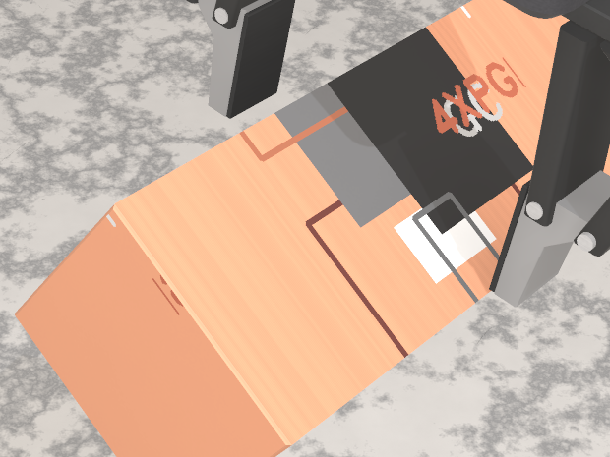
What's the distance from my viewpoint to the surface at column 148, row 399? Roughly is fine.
around 42 centimeters
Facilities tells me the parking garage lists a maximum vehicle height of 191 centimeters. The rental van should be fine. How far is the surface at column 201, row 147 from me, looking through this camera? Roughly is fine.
around 183 centimeters
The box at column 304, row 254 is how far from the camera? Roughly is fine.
around 42 centimeters
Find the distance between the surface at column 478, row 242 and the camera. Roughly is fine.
around 45 centimeters
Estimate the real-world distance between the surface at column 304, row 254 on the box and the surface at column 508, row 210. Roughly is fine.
around 7 centimeters
